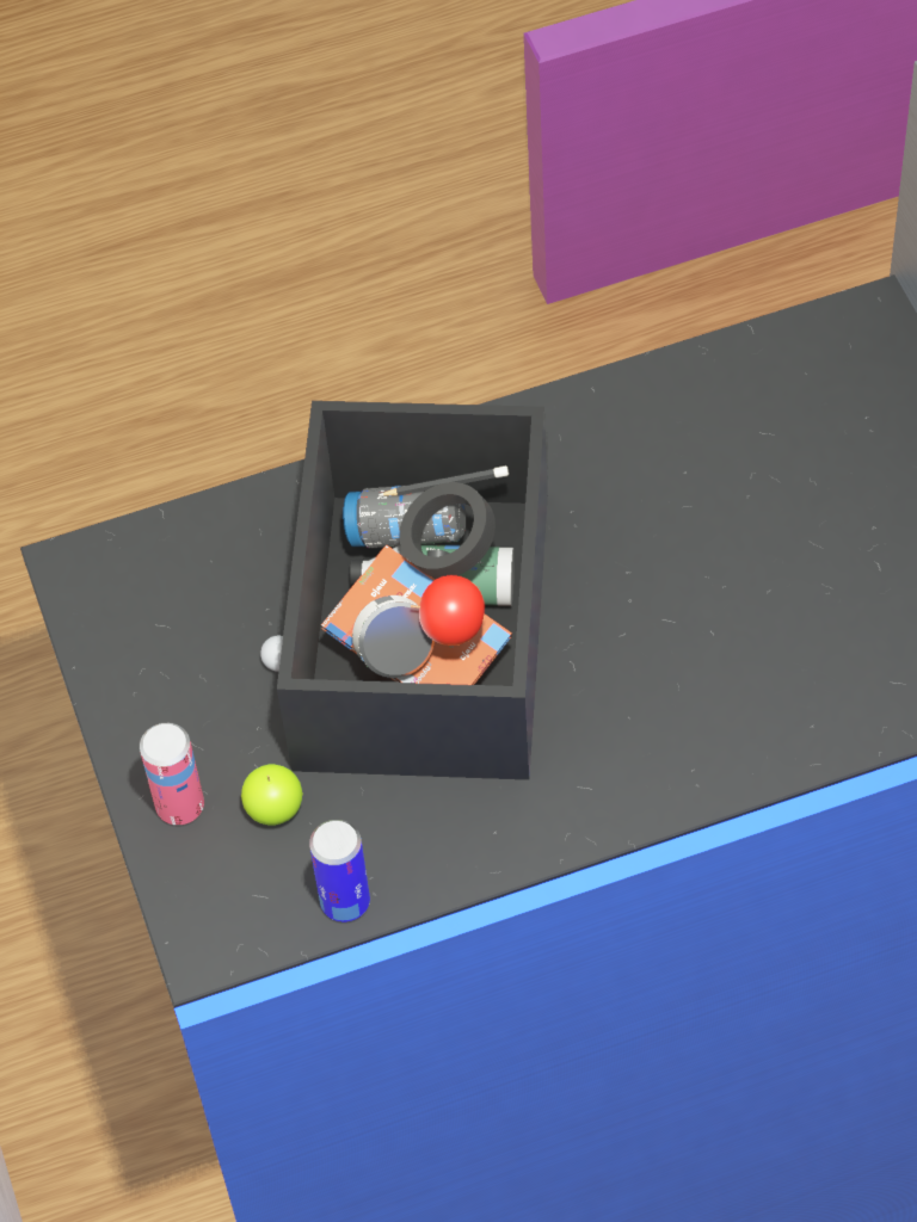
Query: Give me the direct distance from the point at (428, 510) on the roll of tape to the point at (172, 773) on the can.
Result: 0.41 metres
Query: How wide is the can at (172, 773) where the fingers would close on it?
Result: 0.05 metres
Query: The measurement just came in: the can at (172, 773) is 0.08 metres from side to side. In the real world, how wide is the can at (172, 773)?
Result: 0.08 metres
